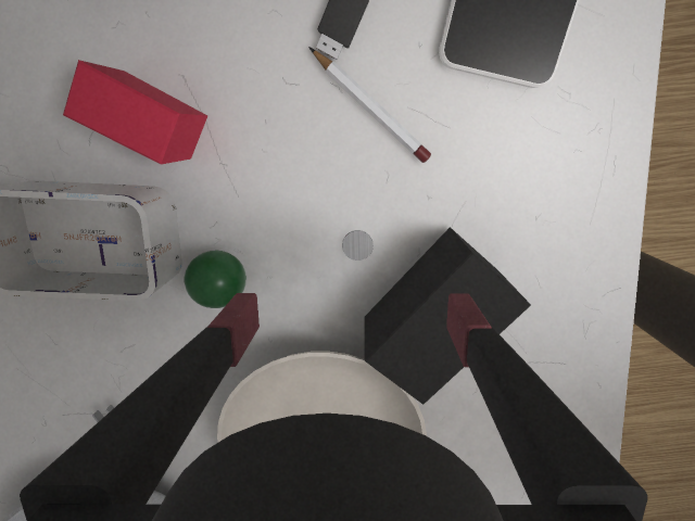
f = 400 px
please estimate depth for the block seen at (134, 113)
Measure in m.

0.222 m

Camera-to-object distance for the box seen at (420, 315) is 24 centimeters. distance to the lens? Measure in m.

0.24 m

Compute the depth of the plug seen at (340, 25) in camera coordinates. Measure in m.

0.242 m

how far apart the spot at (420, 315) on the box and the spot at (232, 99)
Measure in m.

0.185 m

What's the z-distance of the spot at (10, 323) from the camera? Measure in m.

0.325 m

